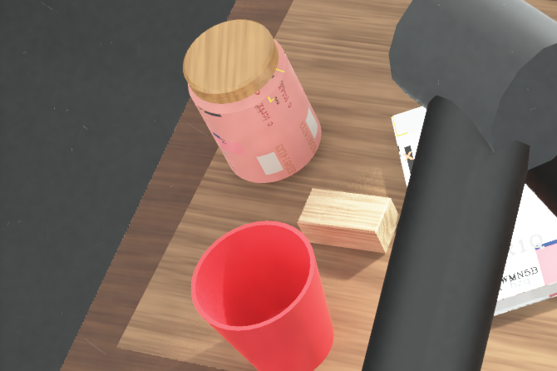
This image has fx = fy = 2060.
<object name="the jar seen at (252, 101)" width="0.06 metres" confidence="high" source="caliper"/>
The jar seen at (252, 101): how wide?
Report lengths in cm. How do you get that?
Physical span = 6.0 cm (given)
There's nothing to calculate: the width is 6.0 cm.
